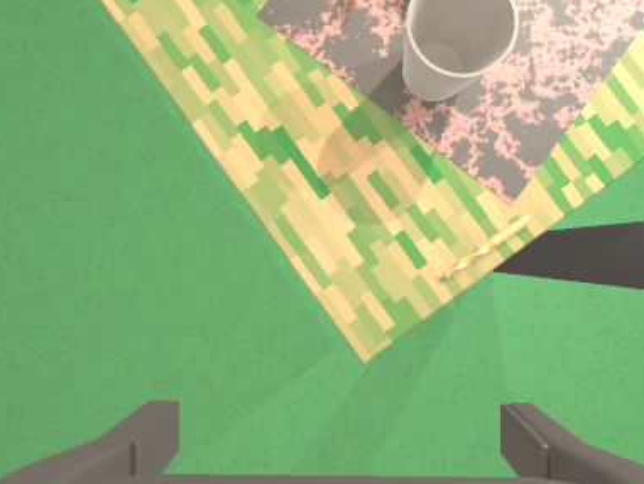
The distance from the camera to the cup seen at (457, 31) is 424 mm.
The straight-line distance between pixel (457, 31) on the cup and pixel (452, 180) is 136 mm.
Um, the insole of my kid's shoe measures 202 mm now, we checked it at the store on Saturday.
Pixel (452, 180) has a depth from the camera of 449 mm.
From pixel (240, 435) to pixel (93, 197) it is 802 mm.
